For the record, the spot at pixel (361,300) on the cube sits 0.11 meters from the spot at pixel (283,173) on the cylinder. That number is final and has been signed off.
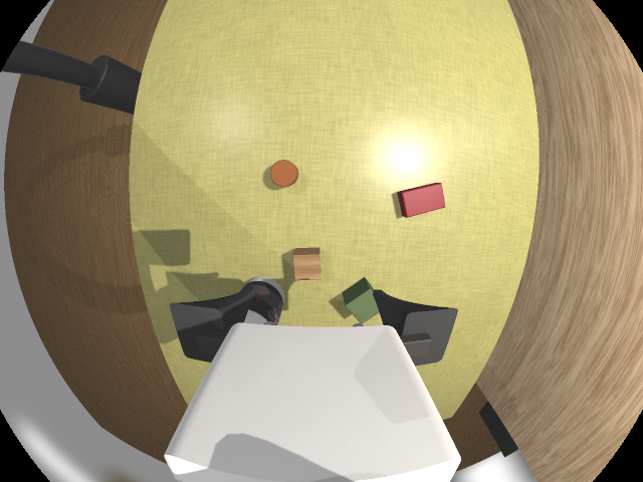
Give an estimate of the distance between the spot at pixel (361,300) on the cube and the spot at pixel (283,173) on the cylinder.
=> 0.11 meters
